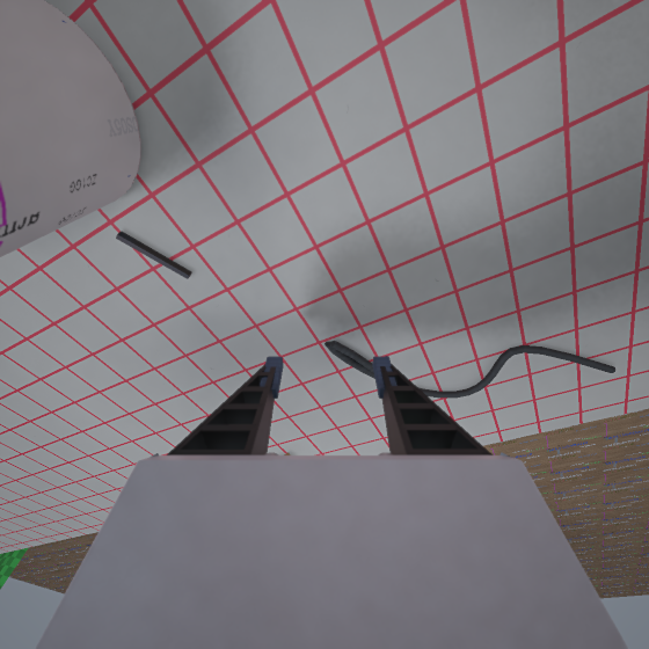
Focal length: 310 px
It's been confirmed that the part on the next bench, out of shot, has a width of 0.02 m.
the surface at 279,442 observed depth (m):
0.27
